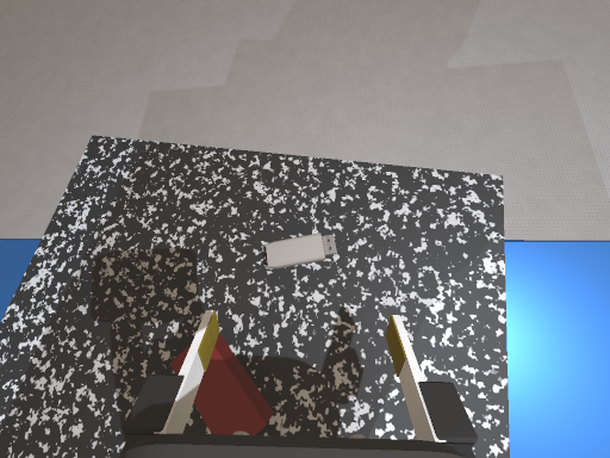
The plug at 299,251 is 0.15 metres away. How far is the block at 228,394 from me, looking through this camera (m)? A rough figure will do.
0.13 metres

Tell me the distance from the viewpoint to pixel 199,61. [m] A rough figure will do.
0.92 metres

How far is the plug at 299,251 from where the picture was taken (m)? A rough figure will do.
0.15 metres

